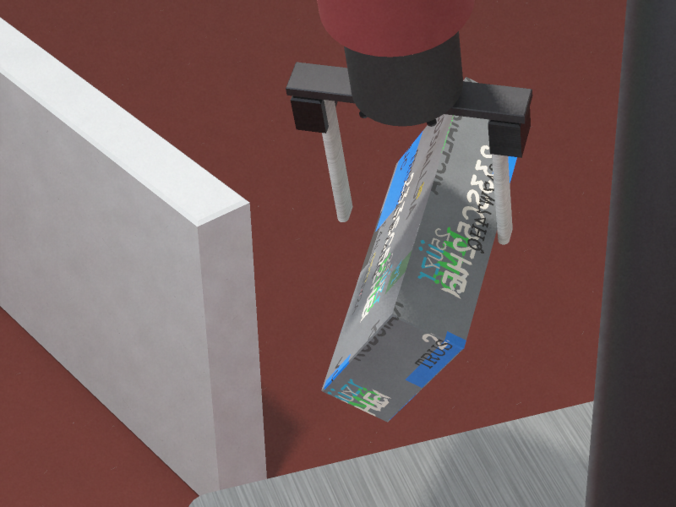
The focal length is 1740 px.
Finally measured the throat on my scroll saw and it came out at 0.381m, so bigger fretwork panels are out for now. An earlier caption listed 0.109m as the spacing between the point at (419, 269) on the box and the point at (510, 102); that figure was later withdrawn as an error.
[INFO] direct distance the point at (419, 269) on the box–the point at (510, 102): 0.102m
